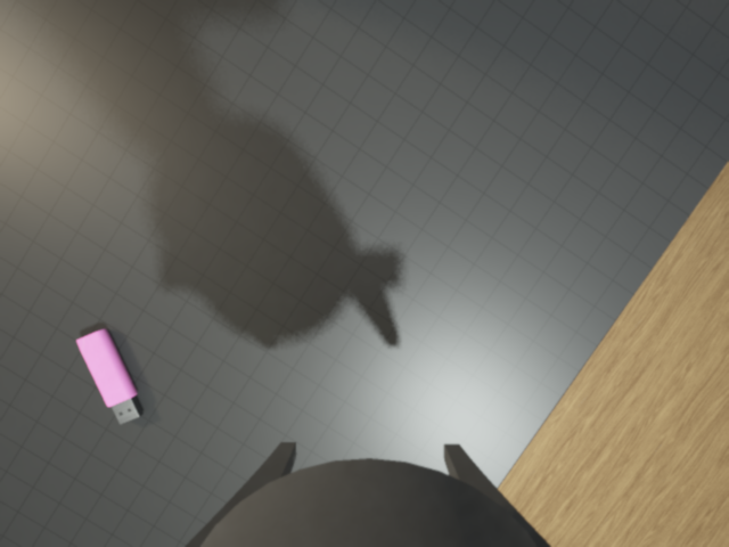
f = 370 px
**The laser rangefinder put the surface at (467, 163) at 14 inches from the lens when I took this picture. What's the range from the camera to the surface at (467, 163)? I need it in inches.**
That's given as 14 inches.

